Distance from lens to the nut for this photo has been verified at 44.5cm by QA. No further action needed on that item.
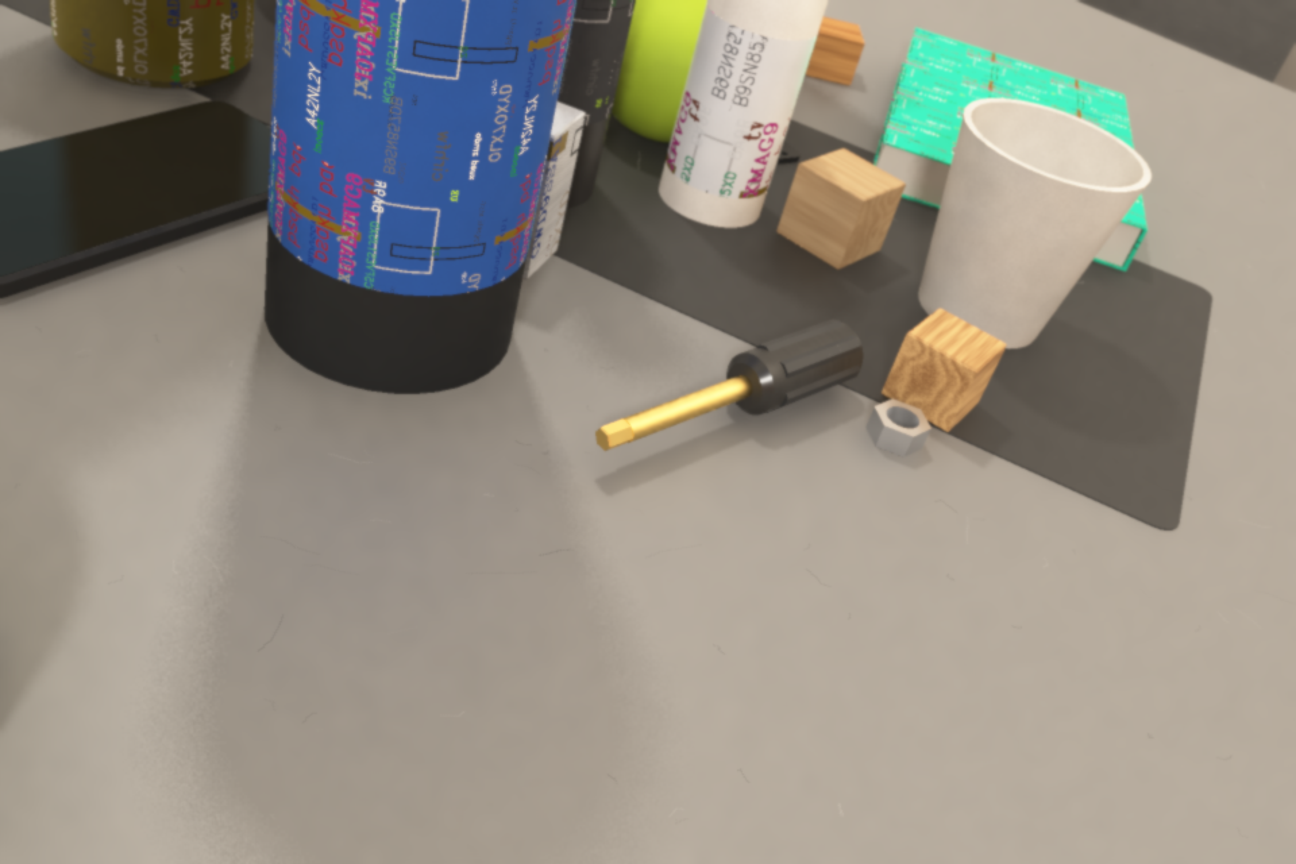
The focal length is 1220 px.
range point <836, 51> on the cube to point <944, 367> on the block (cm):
33.5
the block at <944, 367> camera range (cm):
45.6
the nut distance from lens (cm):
44.5
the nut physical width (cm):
2.1
